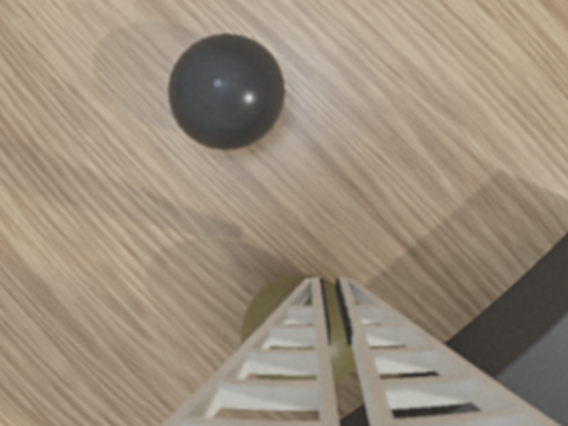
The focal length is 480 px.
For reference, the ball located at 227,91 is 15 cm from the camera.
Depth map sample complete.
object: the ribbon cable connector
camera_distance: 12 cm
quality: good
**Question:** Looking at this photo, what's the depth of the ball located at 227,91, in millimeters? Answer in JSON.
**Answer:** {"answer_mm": 150}

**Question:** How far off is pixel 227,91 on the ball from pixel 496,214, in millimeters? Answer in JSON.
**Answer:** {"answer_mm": 128}

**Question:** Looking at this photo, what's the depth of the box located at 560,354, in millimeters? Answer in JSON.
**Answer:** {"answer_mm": 155}

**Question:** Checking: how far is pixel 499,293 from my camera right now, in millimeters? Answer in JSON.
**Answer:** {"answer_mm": 201}

